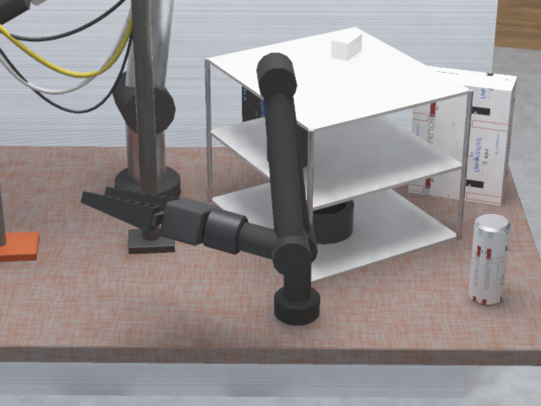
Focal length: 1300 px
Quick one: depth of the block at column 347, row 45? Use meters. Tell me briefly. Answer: I'd estimate 2.11 meters.
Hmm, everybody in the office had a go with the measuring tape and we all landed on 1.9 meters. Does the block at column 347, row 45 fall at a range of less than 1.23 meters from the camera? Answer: No
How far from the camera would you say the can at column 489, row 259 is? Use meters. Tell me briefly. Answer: Depth: 1.73 meters.
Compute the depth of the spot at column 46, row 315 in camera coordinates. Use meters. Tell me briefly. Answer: 1.74 meters.
